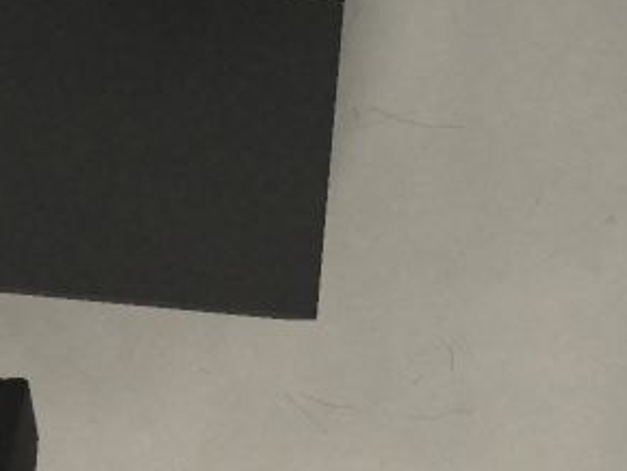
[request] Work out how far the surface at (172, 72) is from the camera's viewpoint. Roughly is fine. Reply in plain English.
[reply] Looks like 17 centimeters.
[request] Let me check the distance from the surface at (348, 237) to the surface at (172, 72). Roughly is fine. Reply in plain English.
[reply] Somewhere around 11 centimeters.
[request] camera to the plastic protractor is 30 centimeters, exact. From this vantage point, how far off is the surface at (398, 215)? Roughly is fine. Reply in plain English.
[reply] About 27 centimeters from the camera.
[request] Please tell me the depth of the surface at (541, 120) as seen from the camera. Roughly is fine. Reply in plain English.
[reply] The surface at (541, 120) sits about 28 centimeters away.
